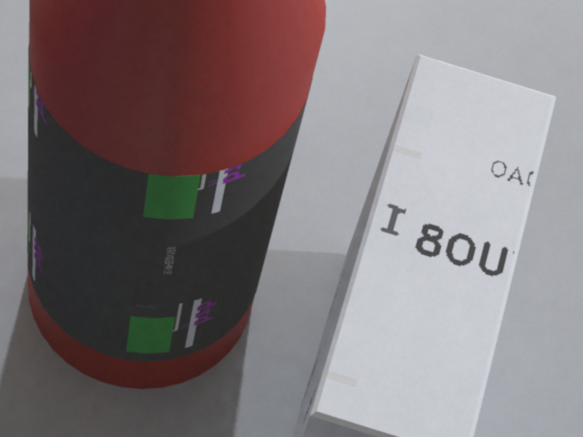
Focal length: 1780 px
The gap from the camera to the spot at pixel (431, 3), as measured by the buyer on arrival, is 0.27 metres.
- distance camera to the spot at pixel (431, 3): 0.27 metres
